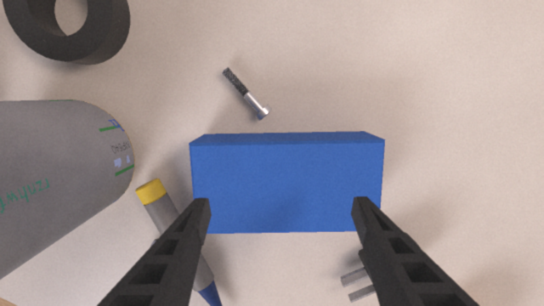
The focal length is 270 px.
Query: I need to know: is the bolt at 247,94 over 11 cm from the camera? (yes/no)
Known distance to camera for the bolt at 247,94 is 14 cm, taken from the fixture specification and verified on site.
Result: yes
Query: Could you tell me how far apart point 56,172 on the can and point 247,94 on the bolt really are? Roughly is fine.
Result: approx. 9 cm
